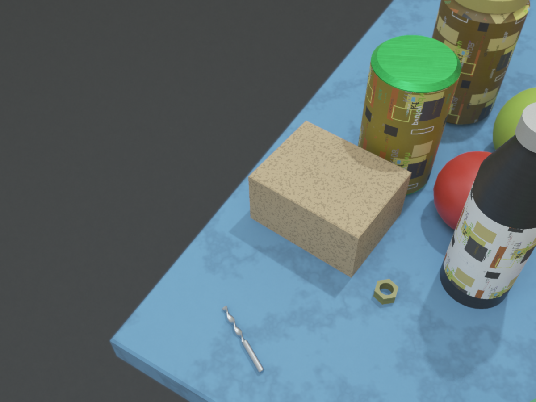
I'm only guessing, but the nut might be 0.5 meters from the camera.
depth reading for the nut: 0.452 meters.
